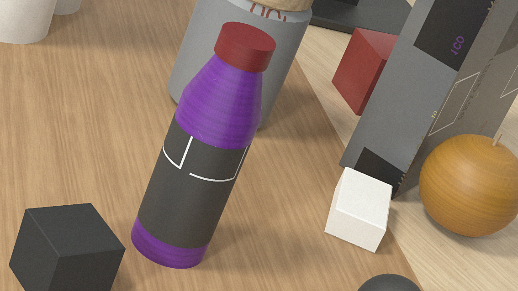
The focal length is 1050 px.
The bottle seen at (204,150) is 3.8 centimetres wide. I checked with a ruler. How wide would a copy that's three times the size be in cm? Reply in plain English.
That comes to 11.4 centimetres.
